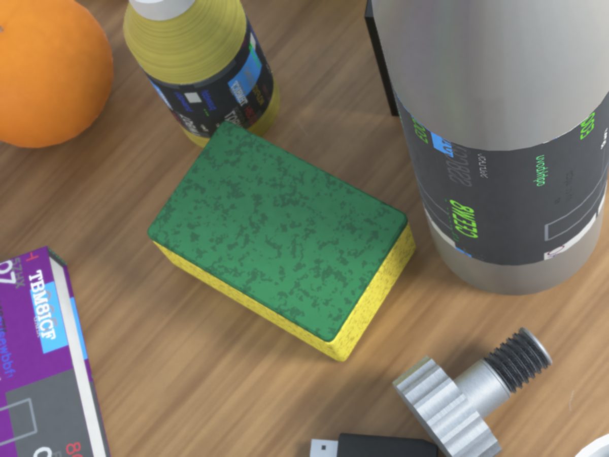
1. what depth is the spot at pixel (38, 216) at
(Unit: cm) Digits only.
56.1
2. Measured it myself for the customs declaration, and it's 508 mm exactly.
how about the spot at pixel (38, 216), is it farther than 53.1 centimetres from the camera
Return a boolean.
false
